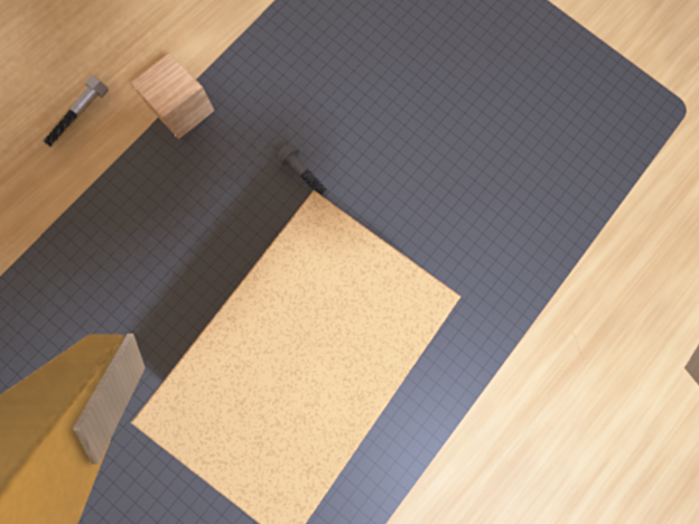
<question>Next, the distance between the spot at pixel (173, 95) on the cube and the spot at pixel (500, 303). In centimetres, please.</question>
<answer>25.8</answer>
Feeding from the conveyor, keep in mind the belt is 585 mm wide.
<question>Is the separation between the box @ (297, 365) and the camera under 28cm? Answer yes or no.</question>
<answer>Yes</answer>
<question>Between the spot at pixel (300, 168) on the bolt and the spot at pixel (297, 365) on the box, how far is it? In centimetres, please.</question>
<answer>14.5</answer>
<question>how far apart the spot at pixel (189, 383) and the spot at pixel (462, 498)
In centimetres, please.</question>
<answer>19</answer>
